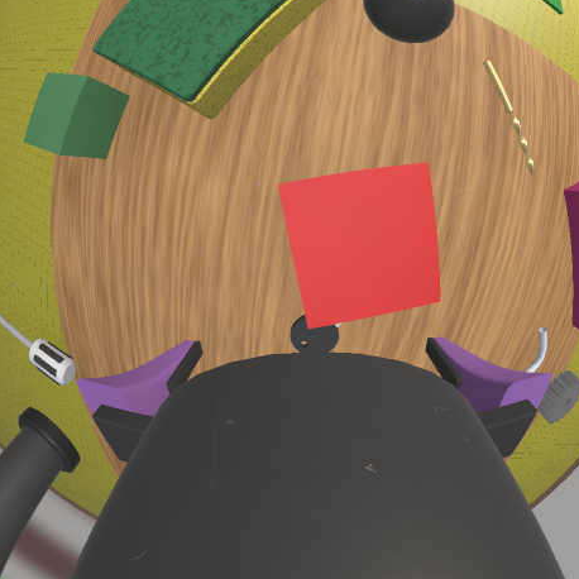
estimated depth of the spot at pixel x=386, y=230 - 0.08 m
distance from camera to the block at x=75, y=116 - 0.081 m
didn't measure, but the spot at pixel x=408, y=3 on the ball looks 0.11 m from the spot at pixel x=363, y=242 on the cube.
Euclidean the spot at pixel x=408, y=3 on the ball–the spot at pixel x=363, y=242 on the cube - 0.102 m
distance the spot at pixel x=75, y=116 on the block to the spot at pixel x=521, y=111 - 0.233 m
